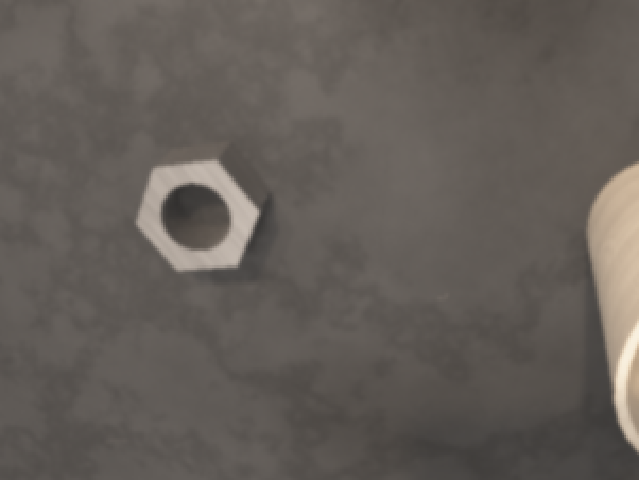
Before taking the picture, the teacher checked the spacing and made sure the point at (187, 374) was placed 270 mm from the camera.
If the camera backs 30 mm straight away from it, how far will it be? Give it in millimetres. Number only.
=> 300
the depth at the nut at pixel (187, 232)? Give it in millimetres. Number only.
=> 232
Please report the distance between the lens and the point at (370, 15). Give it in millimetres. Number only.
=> 204
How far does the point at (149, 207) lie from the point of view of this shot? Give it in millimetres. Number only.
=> 219
